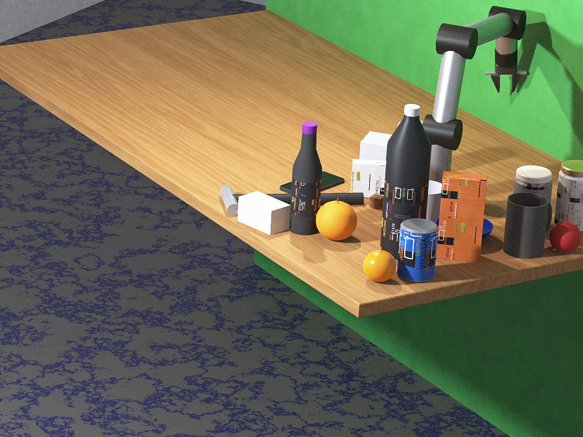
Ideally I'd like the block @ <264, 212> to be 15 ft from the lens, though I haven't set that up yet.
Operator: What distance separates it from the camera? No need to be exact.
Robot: It's about 16 ft away.
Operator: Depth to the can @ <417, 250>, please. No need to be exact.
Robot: 15 ft from the camera.
